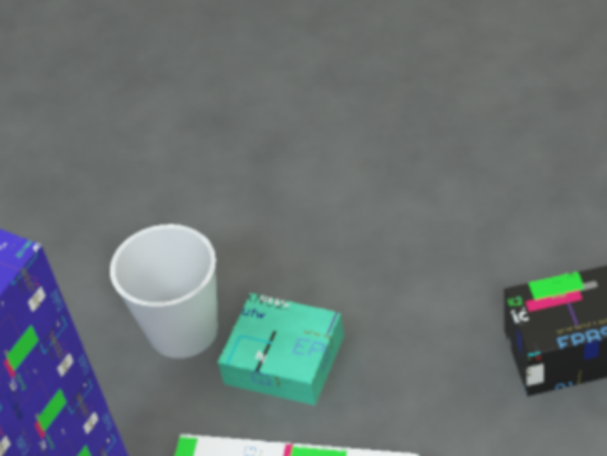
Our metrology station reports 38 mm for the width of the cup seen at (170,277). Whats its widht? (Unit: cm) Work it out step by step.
Real size ~ 3.8 cm (as stated)
No estimate is needed, so the answer is 3.8 cm.
